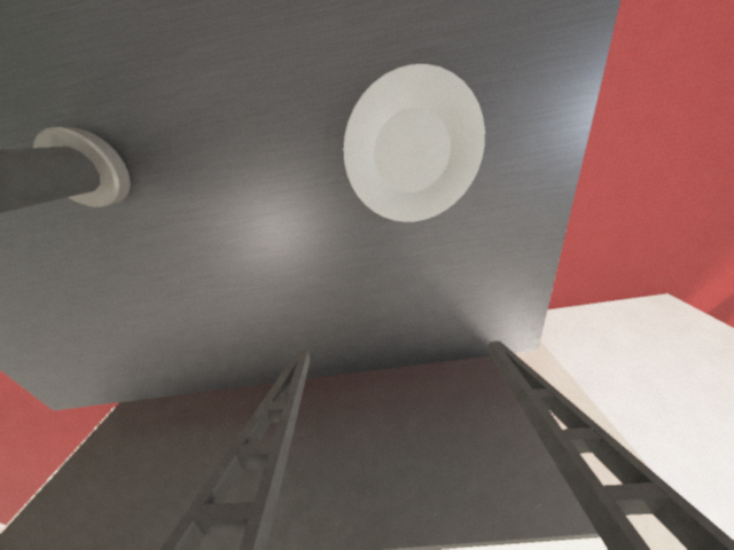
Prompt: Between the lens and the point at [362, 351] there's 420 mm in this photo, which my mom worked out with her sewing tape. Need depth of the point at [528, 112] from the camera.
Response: It's 256 mm away.

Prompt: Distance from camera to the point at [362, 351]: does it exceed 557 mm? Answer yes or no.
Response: no

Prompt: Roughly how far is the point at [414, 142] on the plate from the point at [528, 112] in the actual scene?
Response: I get 118 mm.

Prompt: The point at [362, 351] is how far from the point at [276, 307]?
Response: Straight line: 157 mm.

